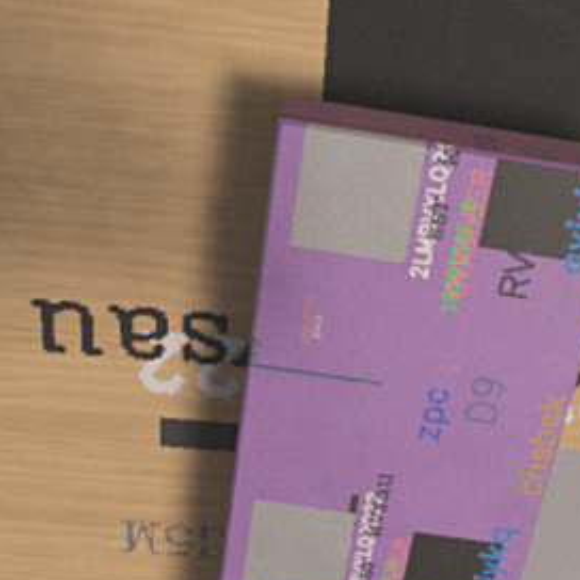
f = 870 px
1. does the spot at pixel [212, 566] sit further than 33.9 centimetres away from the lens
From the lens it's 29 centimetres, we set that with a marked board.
no
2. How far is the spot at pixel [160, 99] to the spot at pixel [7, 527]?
15.1 centimetres
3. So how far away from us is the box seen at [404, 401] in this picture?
22.5 centimetres
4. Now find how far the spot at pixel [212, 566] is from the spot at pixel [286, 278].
12.3 centimetres
